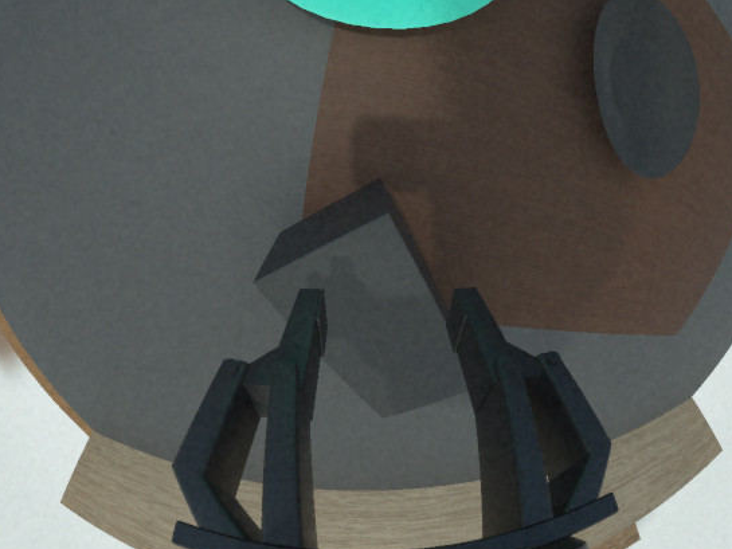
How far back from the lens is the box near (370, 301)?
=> 165 mm
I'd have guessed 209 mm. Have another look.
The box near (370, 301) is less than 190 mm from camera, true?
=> Yes
